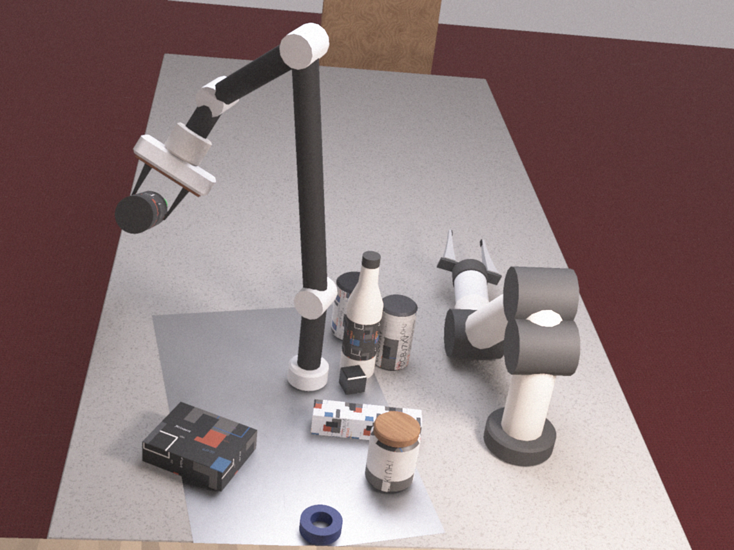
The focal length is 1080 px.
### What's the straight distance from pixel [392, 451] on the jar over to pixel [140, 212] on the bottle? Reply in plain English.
Somewhere around 54cm.

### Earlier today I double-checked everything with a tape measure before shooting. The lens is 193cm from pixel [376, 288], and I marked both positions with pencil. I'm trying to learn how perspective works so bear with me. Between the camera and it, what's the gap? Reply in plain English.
From what you told me, 193cm.

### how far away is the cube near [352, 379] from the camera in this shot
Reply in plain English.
That's 195cm.

